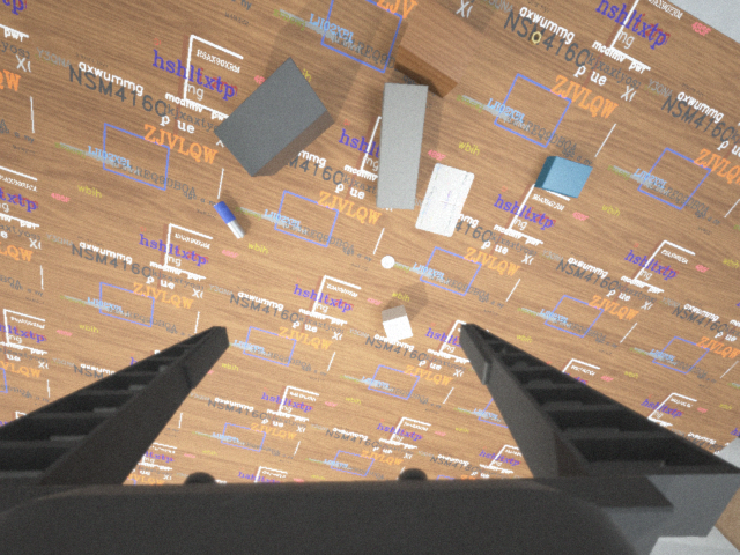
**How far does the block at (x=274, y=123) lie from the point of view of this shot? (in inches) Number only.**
10.5

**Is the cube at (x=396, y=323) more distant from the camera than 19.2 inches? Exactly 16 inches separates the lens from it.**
nope

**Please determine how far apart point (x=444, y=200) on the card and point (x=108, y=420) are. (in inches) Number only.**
14.9

